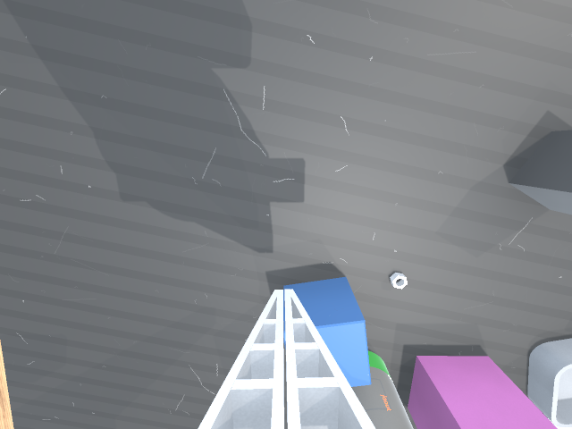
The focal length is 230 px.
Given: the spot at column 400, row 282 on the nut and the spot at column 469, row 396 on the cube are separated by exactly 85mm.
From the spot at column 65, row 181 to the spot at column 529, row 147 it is 300mm.
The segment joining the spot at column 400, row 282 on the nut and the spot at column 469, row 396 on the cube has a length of 85mm.
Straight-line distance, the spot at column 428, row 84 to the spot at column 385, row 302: 148mm.
